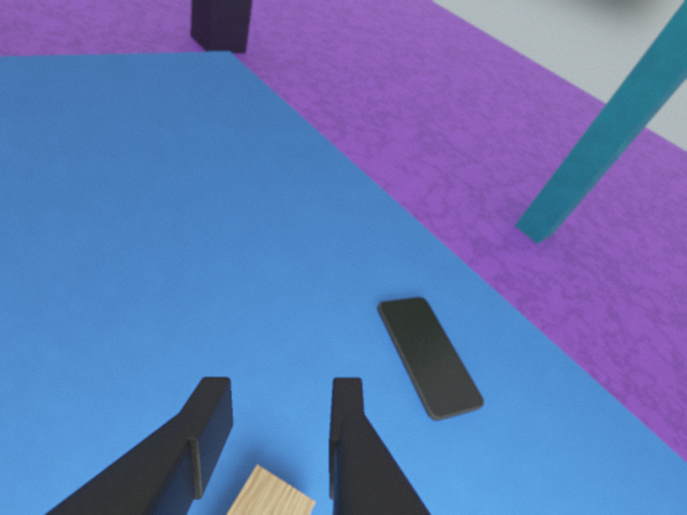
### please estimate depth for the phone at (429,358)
roughly 17.7 inches

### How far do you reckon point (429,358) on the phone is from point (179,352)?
roughly 9.7 inches

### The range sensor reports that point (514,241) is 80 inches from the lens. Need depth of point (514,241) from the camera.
80 inches

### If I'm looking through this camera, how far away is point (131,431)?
roughly 13.9 inches

